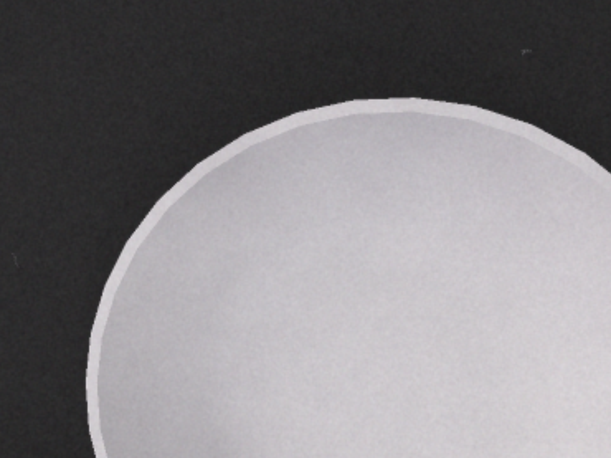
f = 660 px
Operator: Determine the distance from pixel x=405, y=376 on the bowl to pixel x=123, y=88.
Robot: 11.3cm.
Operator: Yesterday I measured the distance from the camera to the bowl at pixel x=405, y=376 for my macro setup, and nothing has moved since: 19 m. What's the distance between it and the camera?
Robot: That 19 m doesn't fit this picture. I'd estimate 18.7cm.
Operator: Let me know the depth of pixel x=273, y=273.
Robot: 18.4cm.
